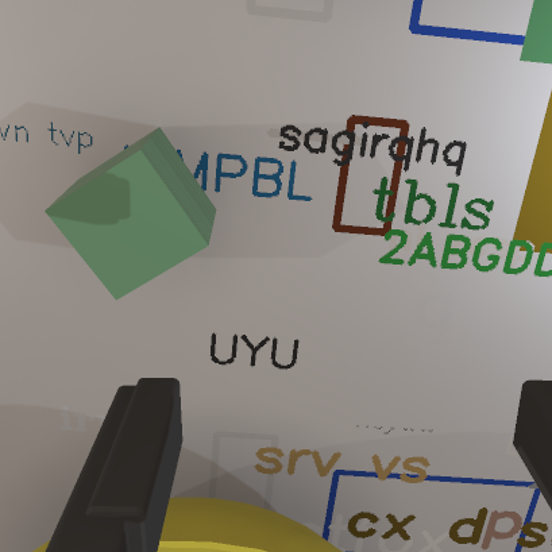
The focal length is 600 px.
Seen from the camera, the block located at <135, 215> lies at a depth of 0.186 meters.
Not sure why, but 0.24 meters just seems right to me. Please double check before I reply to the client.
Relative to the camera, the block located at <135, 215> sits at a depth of 0.186 meters.
